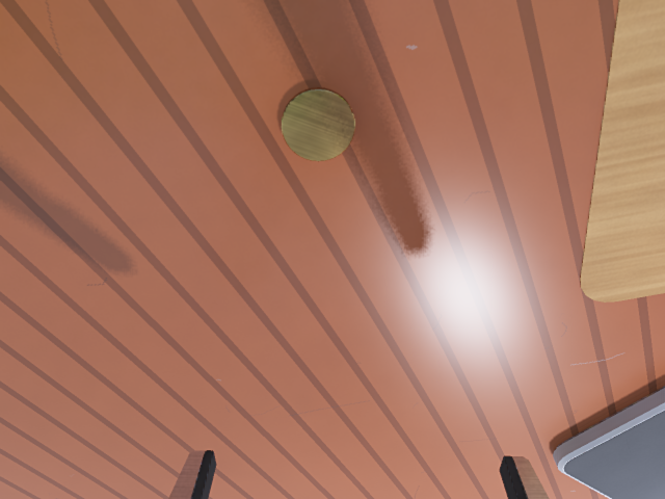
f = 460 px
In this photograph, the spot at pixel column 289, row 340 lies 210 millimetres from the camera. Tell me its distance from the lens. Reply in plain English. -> 210 millimetres from the camera.
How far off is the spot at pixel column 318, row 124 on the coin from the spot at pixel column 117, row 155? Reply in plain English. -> Straight line: 69 millimetres.
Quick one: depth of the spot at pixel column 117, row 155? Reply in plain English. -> 155 millimetres from the camera.
